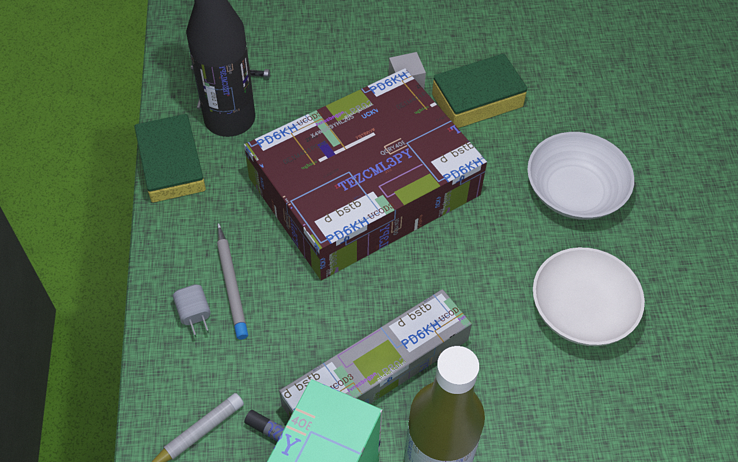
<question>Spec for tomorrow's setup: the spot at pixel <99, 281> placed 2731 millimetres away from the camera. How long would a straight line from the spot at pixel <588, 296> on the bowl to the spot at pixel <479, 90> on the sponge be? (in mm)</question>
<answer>271</answer>
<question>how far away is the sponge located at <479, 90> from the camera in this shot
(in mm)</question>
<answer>1091</answer>
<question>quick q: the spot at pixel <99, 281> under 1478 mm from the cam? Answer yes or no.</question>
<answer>no</answer>
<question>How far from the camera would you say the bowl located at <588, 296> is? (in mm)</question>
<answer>980</answer>
